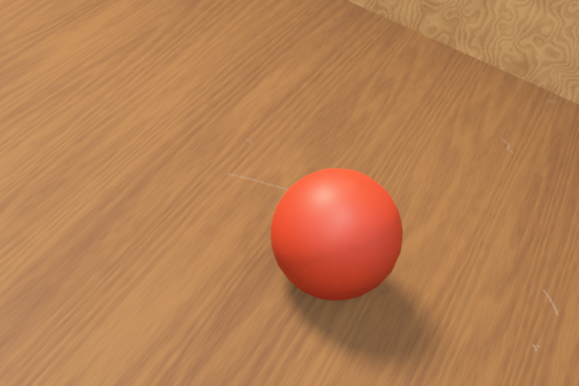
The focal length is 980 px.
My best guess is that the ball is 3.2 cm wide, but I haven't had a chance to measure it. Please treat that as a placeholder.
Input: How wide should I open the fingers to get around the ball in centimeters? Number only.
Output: 4.2
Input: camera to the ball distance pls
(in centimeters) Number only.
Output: 29.6
